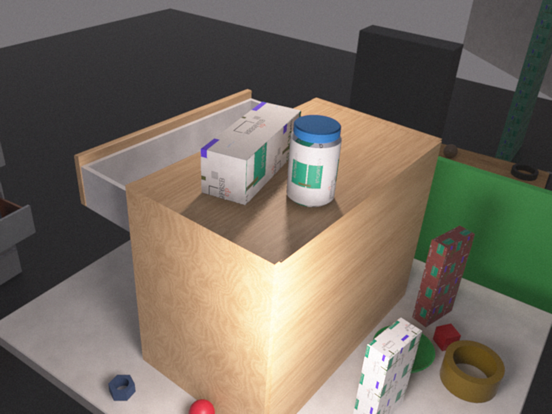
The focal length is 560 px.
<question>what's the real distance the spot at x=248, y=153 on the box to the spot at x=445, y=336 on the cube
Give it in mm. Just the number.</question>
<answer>564</answer>
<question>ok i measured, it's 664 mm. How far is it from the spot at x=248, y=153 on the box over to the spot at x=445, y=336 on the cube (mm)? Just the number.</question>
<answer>664</answer>
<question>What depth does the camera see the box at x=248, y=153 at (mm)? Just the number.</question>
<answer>903</answer>
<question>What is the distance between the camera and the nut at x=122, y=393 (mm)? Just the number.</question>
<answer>1086</answer>
